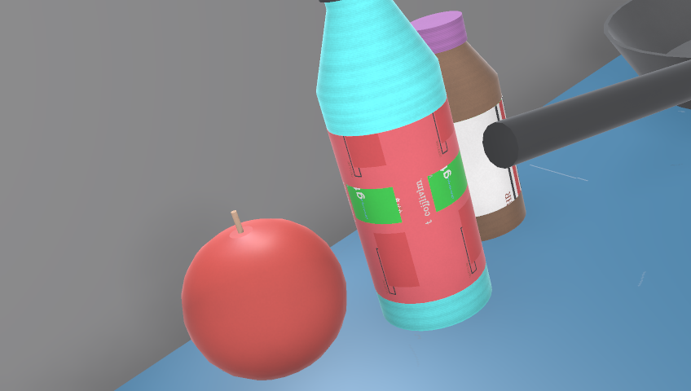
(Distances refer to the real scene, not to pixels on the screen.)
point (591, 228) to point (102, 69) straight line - 0.251 m
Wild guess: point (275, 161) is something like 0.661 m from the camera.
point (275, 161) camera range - 0.438 m
